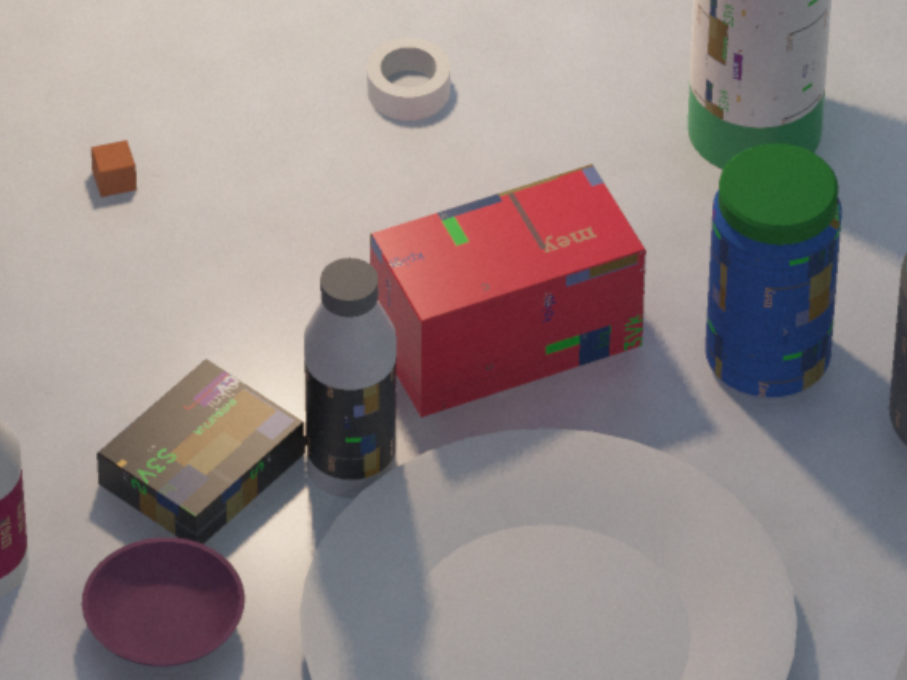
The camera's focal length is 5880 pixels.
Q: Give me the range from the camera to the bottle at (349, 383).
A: 3.06 m
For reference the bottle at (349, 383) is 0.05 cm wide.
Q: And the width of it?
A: 0.05 cm can't be right. It looks like about 0.05 m.
